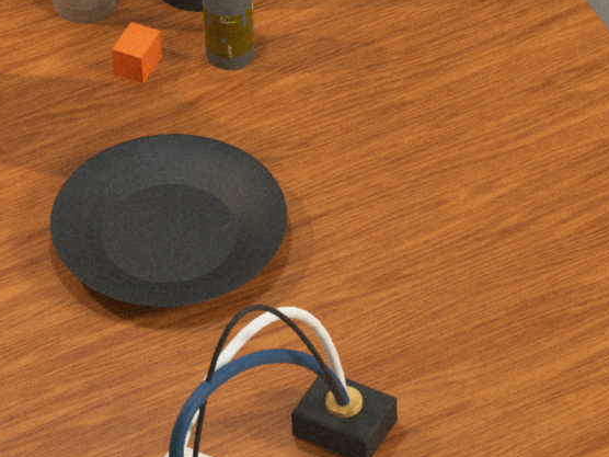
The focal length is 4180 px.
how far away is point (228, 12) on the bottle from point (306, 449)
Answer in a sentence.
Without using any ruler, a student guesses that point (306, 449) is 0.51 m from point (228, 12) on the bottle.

As the crow flies, point (228, 12) on the bottle to point (306, 449) is 0.44 m.

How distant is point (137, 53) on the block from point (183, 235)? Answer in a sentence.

Going straight from point (137, 53) on the block to point (183, 235) covers 0.2 m.

